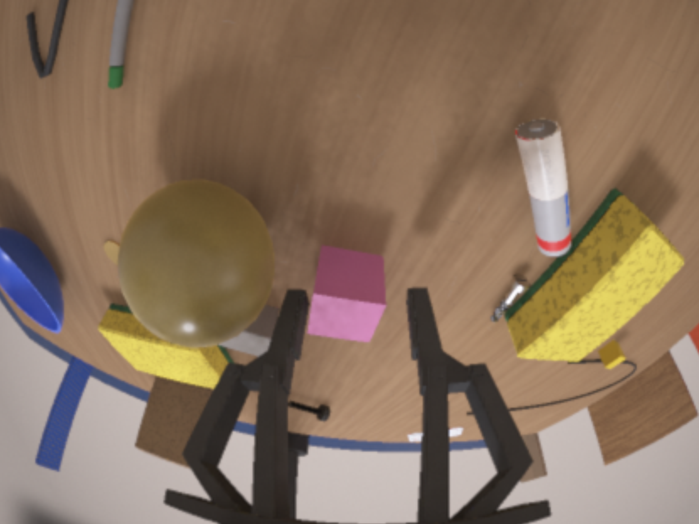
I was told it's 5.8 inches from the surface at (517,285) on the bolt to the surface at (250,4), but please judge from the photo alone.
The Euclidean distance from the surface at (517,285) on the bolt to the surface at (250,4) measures 7.1 inches.
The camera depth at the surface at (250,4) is 2.8 inches.
